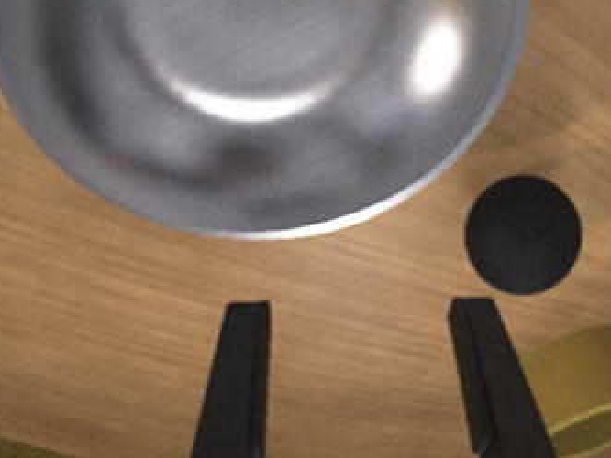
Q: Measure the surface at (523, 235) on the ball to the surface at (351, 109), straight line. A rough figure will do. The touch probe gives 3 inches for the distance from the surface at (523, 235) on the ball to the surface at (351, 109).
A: 3 inches.
